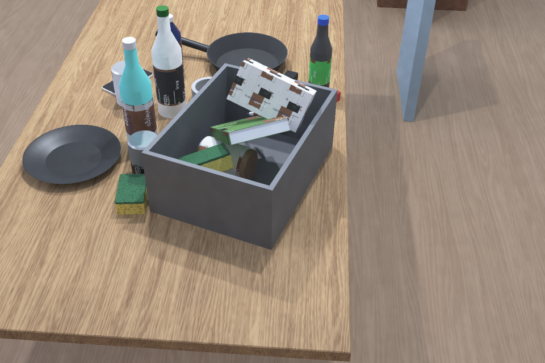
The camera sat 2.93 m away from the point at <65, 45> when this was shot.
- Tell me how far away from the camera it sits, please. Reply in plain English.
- The point at <65, 45> is at a depth of 2.93 m.
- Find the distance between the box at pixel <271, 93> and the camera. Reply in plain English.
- The range from the camera to the box at pixel <271, 93> is 1.21 m.
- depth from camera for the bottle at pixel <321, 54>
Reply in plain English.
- The distance between the lens and the bottle at pixel <321, 54> is 1.44 m.
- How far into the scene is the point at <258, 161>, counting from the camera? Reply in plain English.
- The point at <258, 161> is at a depth of 1.33 m.
